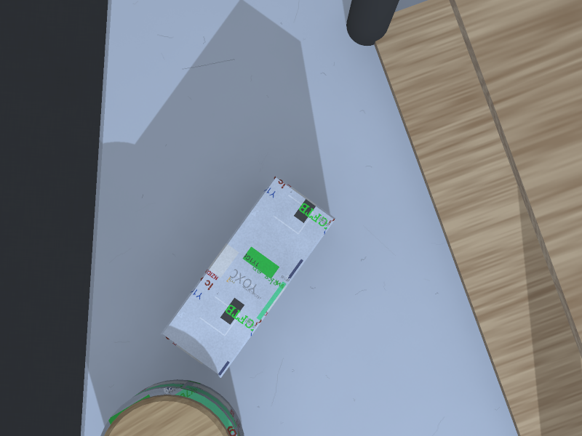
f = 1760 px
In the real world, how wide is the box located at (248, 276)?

roughly 3.3 cm

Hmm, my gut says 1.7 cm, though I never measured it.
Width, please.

roughly 3.3 cm

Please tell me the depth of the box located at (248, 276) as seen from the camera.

roughly 77.8 cm

